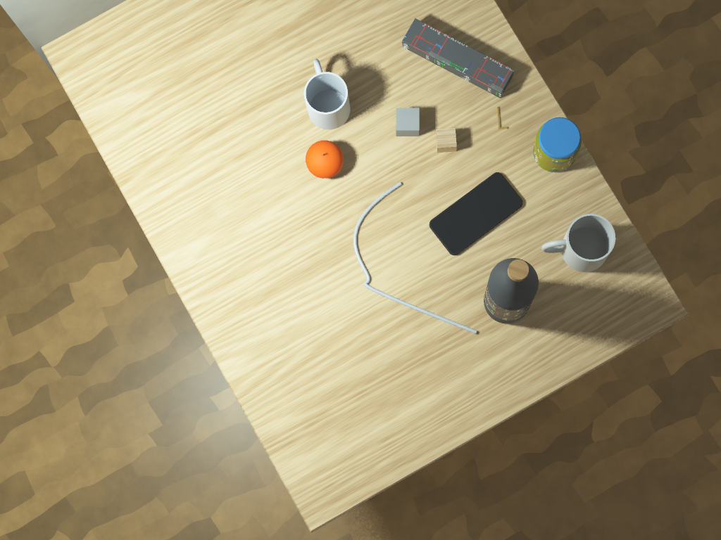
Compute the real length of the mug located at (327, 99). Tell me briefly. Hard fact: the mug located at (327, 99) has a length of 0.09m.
The span of the mug located at (327, 99) along its longest direction is 0.09m.

